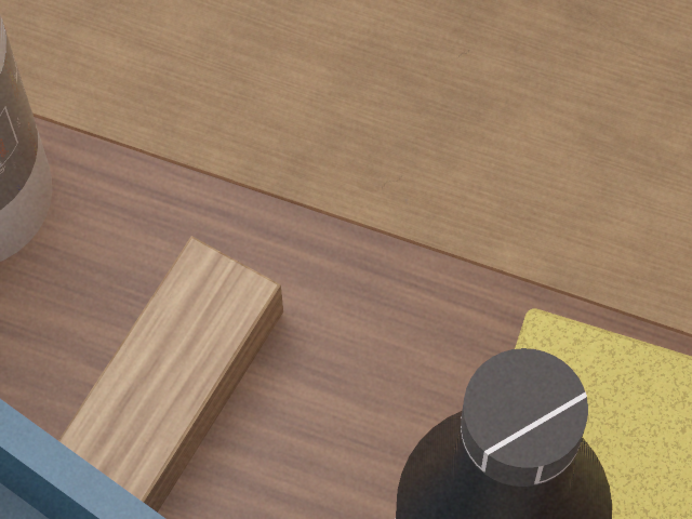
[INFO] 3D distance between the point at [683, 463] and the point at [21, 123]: 24.4 centimeters
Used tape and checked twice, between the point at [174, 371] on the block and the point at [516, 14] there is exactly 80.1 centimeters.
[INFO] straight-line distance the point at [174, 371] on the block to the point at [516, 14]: 80.1 centimeters
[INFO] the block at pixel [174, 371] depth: 78.4 centimeters
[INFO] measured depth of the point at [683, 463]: 77.6 centimeters
